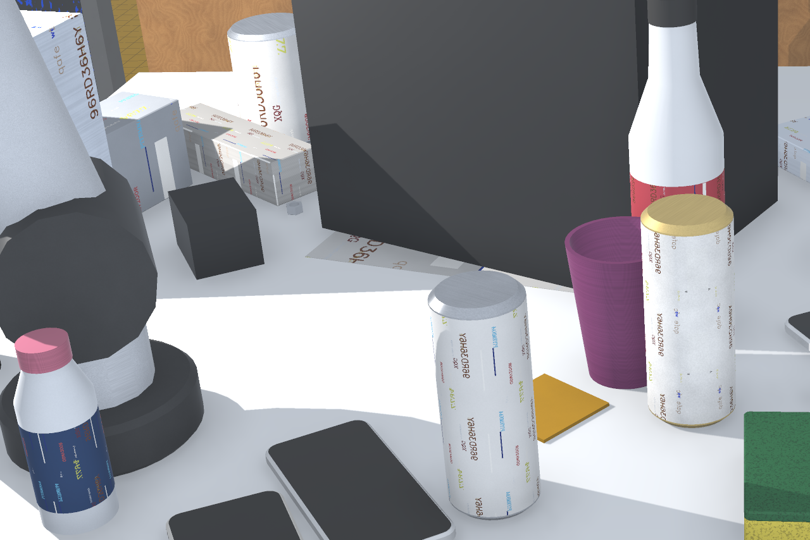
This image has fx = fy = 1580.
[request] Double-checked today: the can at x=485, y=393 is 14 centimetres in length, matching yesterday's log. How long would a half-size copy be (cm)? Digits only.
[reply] 7
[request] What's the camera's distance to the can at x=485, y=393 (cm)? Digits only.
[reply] 84.1
